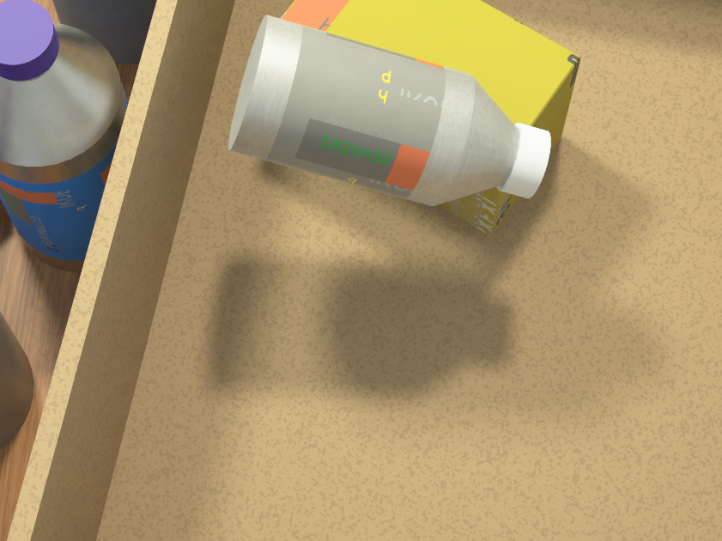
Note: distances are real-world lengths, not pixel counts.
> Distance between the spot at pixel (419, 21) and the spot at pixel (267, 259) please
The spot at pixel (419, 21) and the spot at pixel (267, 259) are 0.136 metres apart.
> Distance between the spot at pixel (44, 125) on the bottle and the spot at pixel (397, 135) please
Straight-line distance, the spot at pixel (44, 125) on the bottle to the spot at pixel (397, 135): 0.144 metres.
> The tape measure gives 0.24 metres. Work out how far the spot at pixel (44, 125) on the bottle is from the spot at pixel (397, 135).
Straight-line distance, the spot at pixel (44, 125) on the bottle to the spot at pixel (397, 135): 0.24 metres.
